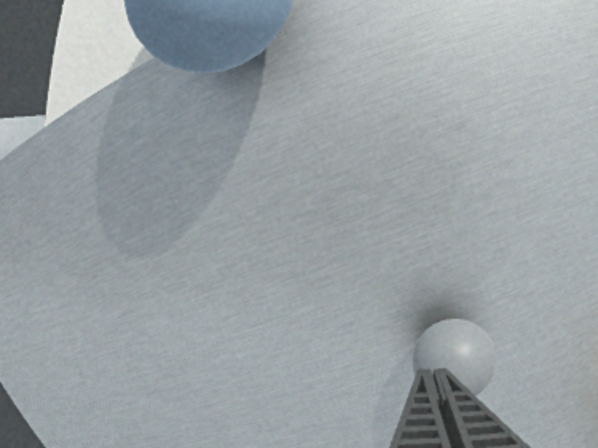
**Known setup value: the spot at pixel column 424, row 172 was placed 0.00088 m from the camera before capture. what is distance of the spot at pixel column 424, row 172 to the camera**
About 0.192 m, going by the photo. Is 0.00088 m a typo?

